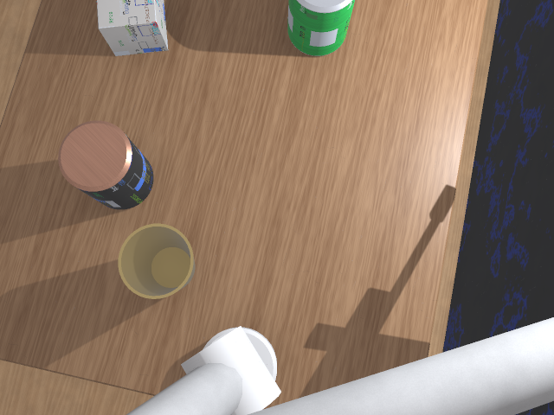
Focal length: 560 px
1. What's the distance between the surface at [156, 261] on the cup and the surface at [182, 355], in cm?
11.1
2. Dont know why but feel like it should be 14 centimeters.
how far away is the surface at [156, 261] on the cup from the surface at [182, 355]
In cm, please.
11.1
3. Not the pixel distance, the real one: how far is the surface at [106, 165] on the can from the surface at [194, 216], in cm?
13.6
